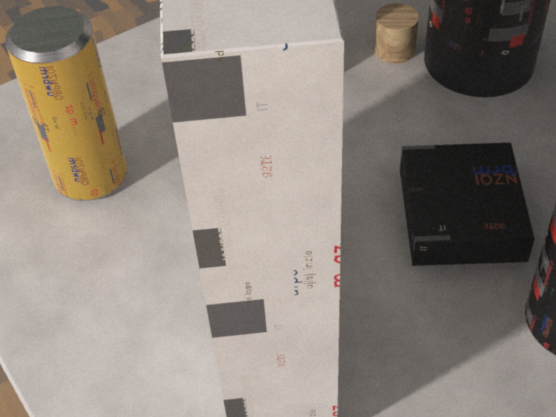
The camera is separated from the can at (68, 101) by 56.8 centimeters.
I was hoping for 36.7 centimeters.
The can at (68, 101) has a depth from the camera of 56.8 centimeters.
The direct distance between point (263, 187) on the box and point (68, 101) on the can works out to 25.9 centimeters.
